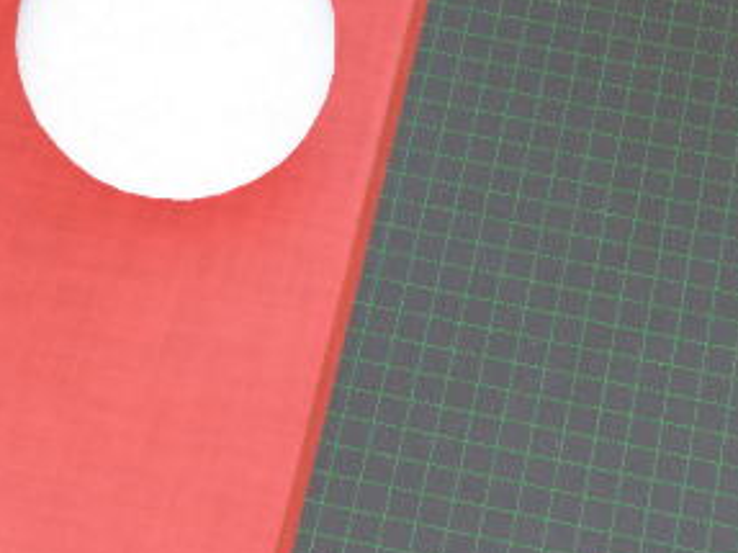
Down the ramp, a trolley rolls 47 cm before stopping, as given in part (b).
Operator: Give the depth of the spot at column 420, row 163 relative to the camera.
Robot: Roughly 143.6 cm from the viewpoint.
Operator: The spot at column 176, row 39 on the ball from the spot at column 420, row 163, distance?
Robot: About 110.4 cm, straight-line.
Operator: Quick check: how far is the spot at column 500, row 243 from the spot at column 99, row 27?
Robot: Around 108.1 cm, point to point.
